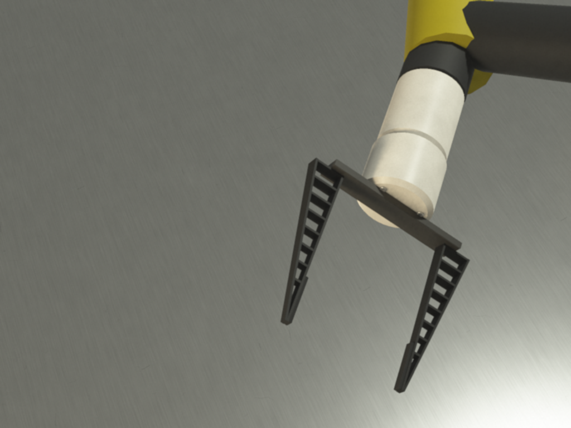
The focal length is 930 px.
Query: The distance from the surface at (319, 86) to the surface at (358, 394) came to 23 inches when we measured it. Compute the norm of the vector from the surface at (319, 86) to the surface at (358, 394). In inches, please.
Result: 23 inches.
